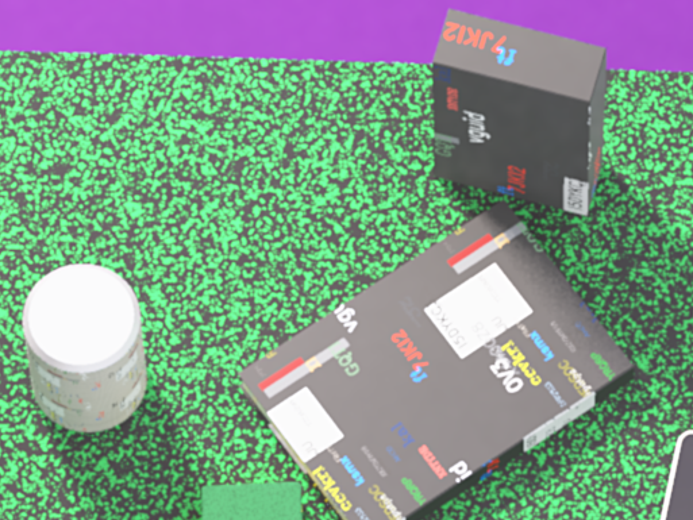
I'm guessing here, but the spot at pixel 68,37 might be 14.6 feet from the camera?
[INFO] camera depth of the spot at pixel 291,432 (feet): 16
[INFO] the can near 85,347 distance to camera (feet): 15.8
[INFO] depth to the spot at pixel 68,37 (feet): 19
